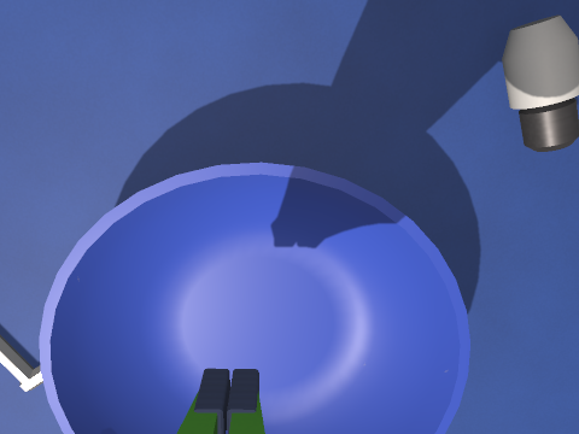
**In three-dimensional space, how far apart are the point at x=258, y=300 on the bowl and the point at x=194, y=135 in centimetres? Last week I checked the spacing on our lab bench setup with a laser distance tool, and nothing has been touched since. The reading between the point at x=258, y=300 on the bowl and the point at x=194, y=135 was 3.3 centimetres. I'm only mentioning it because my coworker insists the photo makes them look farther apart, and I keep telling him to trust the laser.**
3.3cm

